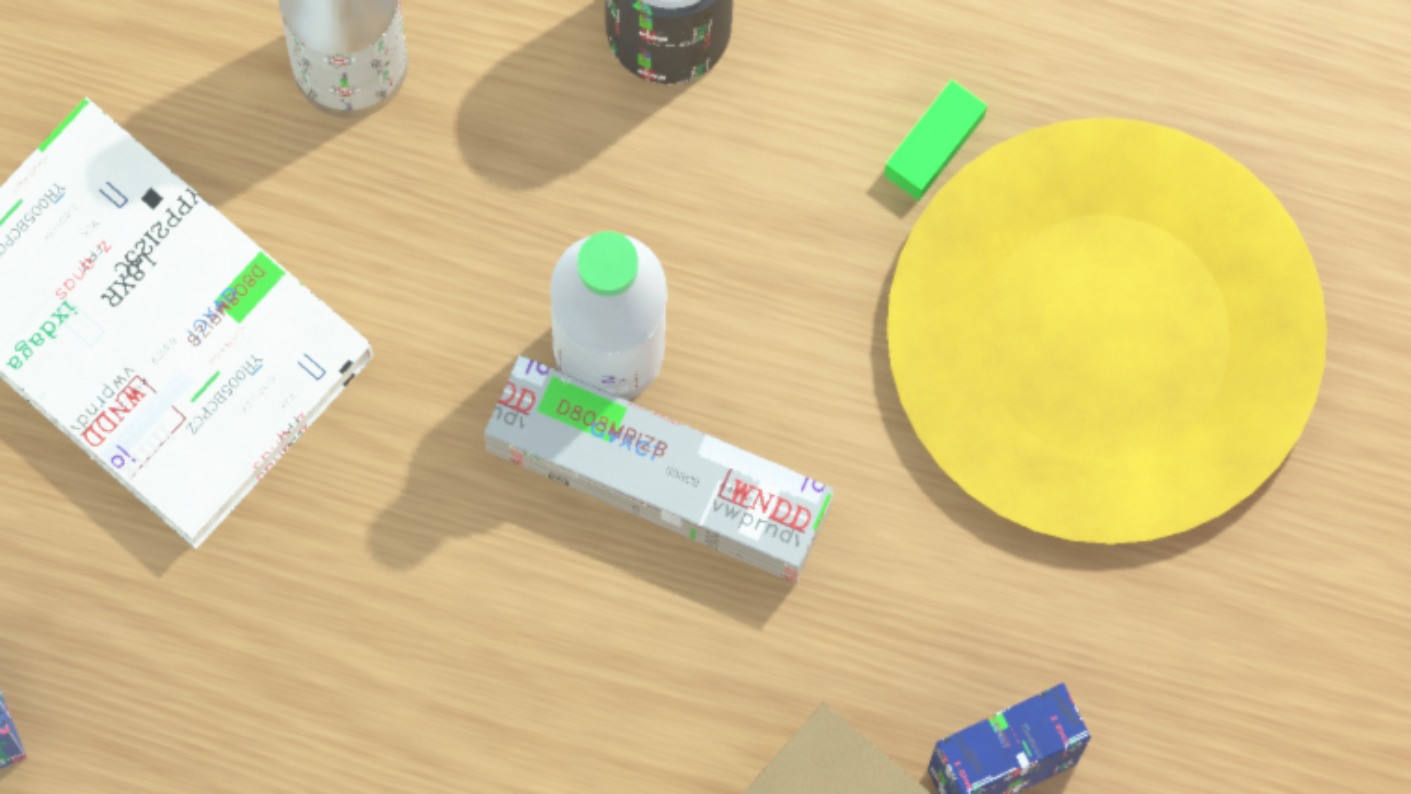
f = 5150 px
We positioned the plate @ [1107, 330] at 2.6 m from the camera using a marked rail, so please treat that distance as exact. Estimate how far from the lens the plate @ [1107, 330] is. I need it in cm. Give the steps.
Distance = 260.0 cm (given)
No estimate is needed, so the answer is 260.0 cm.
